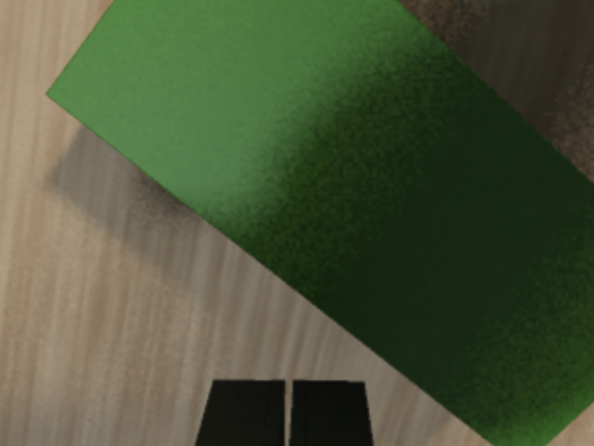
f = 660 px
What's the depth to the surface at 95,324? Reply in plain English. The distance from the camera to the surface at 95,324 is 158 millimeters.
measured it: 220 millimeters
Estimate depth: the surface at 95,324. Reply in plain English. Measured from the camera, the surface at 95,324 is 220 millimeters away.
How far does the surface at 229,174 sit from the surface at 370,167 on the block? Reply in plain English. In the real scene, the surface at 370,167 on the block and the surface at 229,174 are separated by 32 millimeters, point to point.
